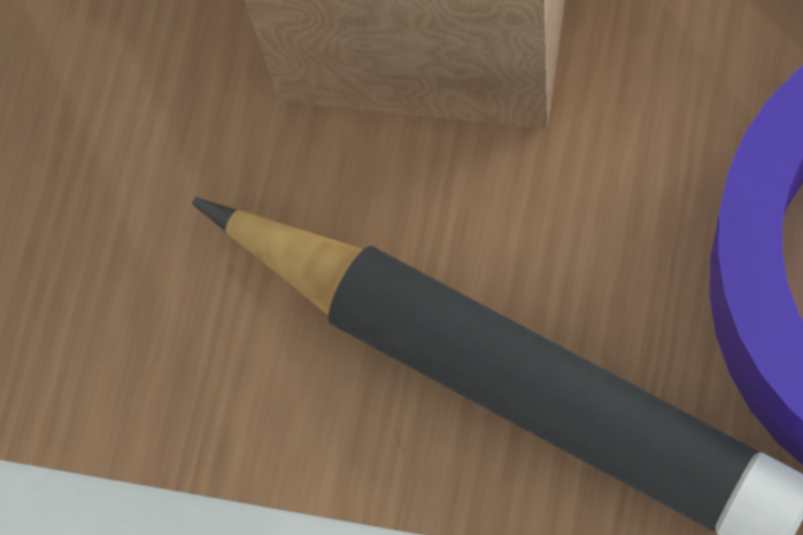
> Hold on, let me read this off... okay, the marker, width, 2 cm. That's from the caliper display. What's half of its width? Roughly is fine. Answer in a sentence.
It works out to 1 cm.
